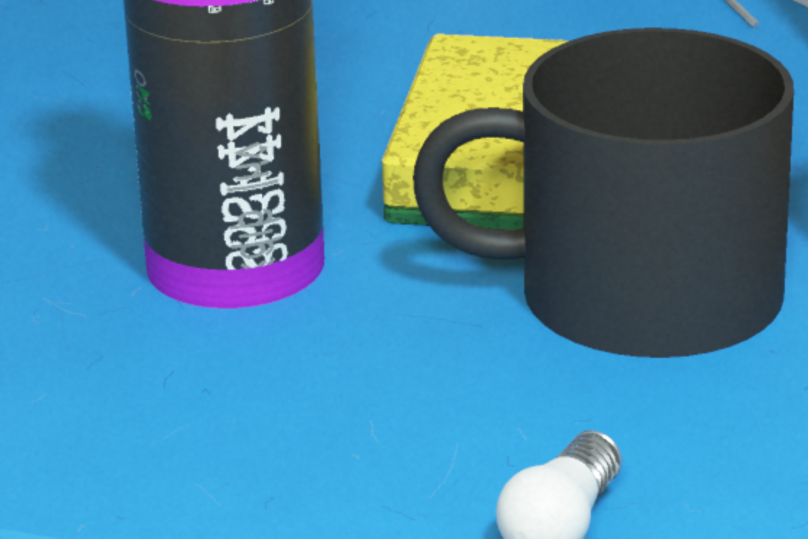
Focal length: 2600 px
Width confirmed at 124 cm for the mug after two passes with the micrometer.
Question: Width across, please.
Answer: I think there's been a mix-up: it looks like 124 millimetres, not 124 cm.

